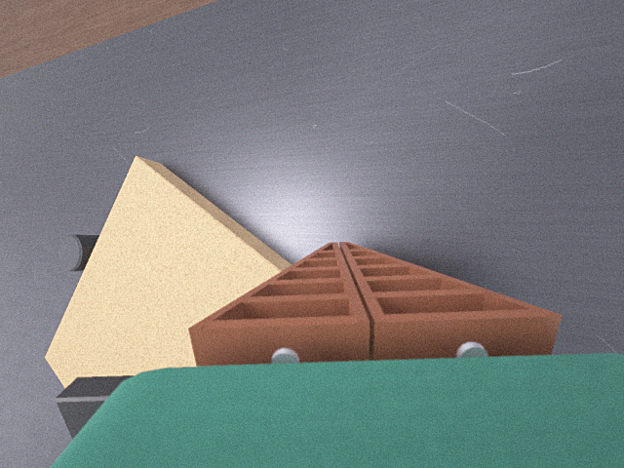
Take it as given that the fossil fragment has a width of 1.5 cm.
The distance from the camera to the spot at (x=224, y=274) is 15.5 cm.
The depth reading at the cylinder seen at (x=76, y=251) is 20.2 cm.
